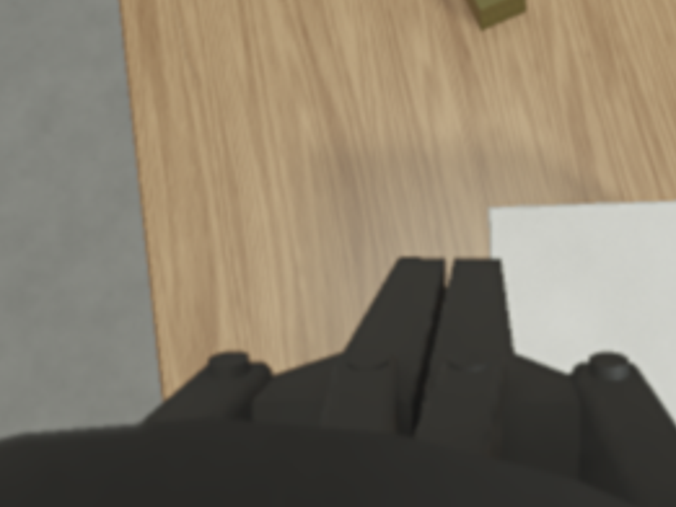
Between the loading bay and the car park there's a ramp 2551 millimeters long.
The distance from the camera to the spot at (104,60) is 1415 millimeters.
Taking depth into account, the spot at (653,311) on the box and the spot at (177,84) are 206 millimeters apart.
